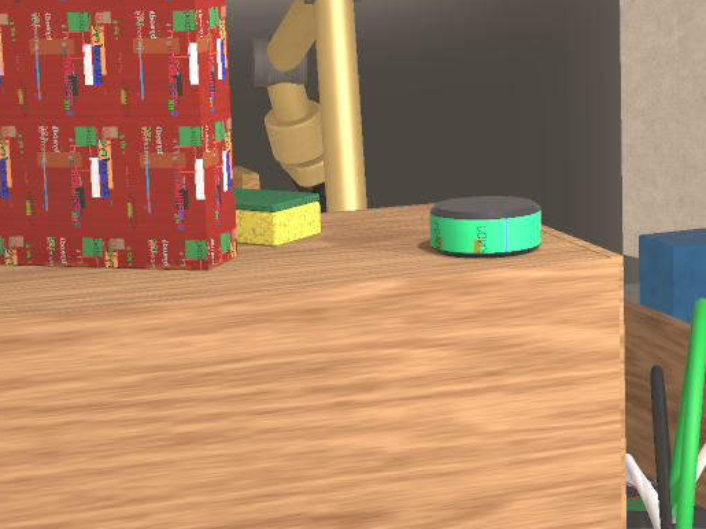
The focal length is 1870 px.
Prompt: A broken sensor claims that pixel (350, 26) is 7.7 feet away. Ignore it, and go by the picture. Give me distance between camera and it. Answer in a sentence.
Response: Pixel (350, 26) has a depth from the camera of 6.6 feet.

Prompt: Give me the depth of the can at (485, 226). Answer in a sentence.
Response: The camera sees the can at (485, 226) at a depth of 4.5 feet.

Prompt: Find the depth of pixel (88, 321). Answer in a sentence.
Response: The range from the camera to pixel (88, 321) is 4.1 feet.

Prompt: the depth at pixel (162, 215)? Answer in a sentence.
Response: The camera is separated from pixel (162, 215) by 4.6 feet.

